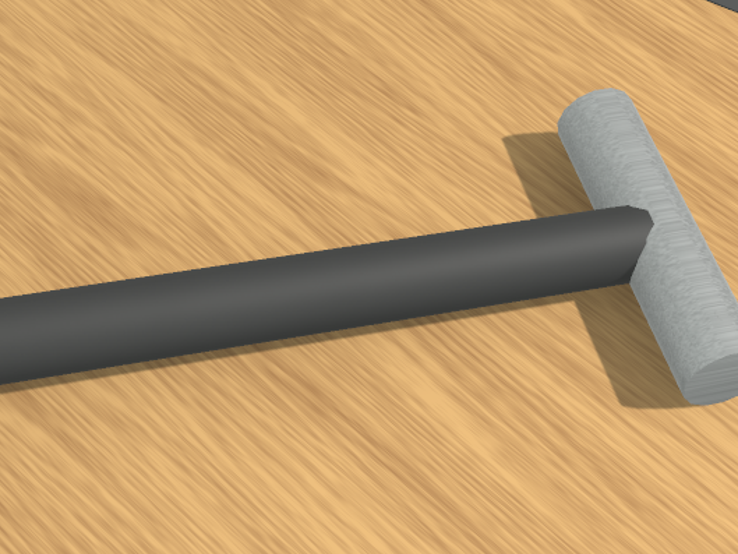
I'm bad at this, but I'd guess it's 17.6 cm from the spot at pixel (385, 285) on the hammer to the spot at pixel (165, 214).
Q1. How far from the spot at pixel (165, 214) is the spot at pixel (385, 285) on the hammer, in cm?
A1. About 8.3 cm.

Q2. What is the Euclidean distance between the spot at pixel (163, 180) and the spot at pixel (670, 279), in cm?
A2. About 16.5 cm.

